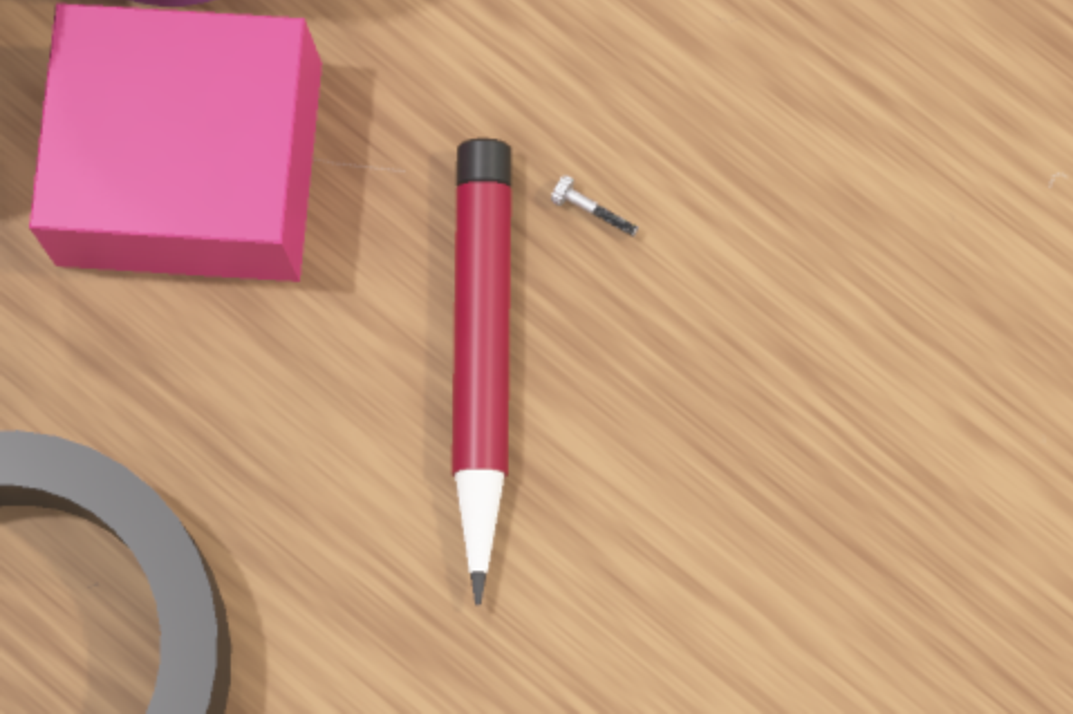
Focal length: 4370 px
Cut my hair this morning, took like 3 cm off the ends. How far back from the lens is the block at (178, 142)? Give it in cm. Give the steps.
Physical span: about 6.4 cm
Opposite edges: (40, 133), (313, 151)
Apparent span = sqrt((313 - 40)^2 + (151 - 133)^2) = 274 px
Distance = focal length * physical span / apparent span = 4370 * 6.4 / 274 = 102.1 cm
